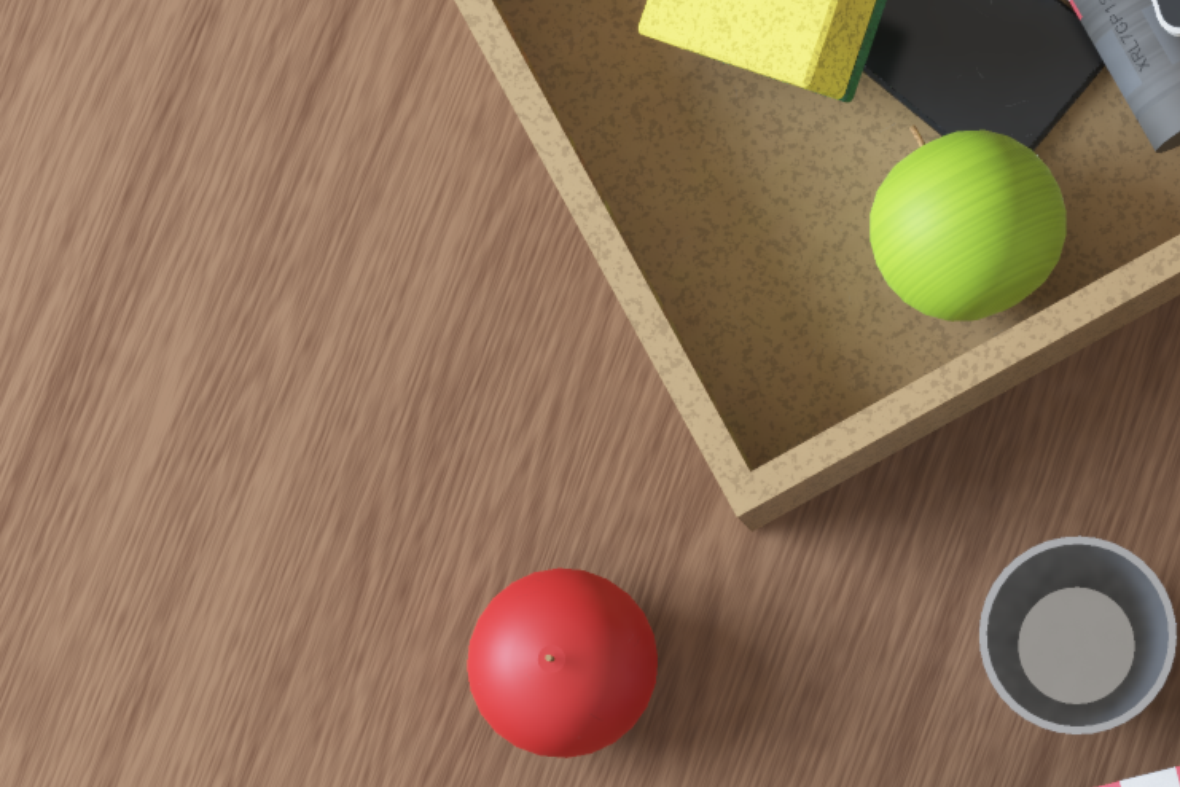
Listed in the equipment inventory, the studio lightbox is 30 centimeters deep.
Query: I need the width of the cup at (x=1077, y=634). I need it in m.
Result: roughly 0.08 meters
